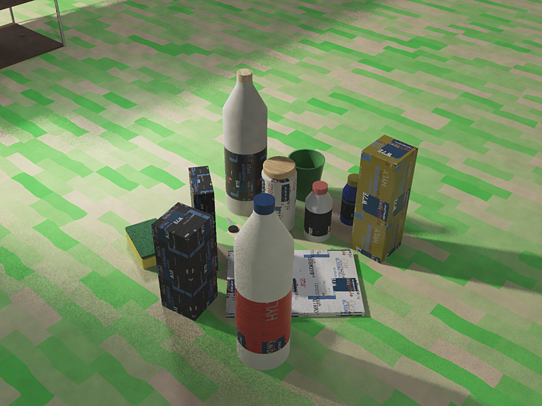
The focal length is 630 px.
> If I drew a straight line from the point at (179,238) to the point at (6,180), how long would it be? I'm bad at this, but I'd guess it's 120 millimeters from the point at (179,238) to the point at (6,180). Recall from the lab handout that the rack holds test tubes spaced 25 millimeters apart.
Straight line: 642 millimeters.
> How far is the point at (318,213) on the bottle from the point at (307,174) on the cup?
It's about 127 millimeters.
